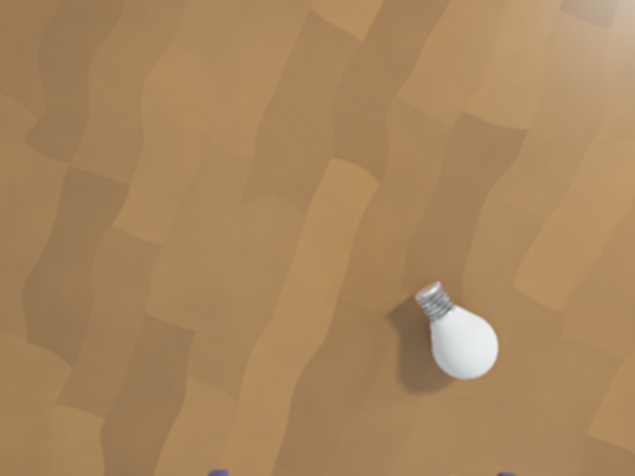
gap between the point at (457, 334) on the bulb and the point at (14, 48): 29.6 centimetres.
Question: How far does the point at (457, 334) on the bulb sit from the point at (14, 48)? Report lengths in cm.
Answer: 29.6 centimetres

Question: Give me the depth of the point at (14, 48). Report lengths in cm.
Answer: 31 centimetres

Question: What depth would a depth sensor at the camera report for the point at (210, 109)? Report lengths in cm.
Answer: 30 centimetres

